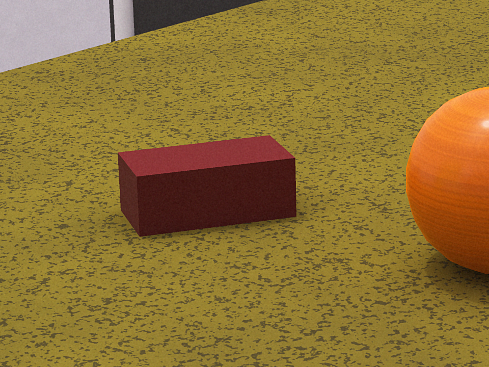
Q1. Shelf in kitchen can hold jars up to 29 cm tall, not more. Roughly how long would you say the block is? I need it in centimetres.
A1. 7.1

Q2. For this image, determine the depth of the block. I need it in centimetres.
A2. 62.6

